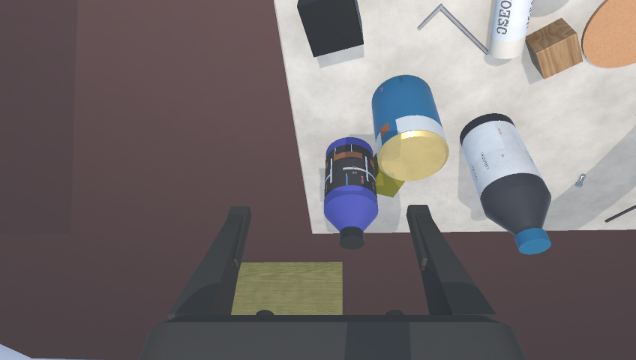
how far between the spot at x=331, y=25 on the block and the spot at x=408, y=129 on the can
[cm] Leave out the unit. 12.4
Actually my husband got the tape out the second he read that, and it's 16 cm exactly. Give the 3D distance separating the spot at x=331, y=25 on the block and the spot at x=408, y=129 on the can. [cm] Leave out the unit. 16
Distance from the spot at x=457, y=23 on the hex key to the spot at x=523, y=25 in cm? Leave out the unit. 8
